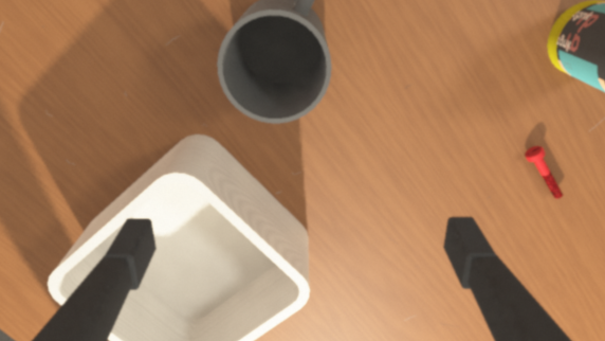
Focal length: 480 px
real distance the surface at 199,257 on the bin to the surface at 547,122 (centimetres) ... 33.5
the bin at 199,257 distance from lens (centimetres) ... 46.3
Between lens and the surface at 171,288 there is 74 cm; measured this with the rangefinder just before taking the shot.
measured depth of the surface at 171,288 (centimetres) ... 74
